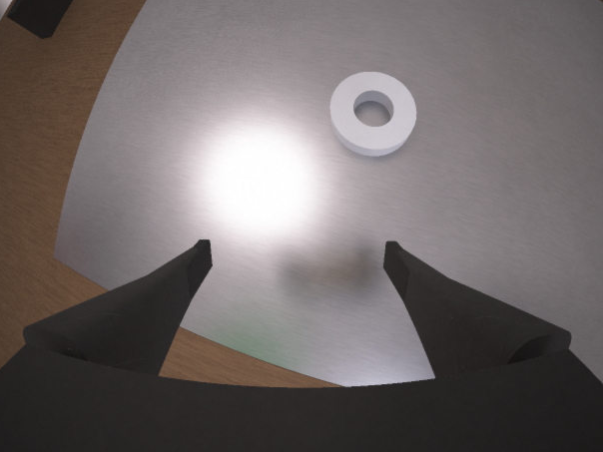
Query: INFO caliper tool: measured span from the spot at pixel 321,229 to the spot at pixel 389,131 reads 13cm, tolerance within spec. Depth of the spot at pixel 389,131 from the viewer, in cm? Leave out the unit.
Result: 30.3
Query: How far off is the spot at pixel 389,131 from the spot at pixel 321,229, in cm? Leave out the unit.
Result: 13
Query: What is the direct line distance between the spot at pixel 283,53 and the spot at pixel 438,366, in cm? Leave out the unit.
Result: 37.9
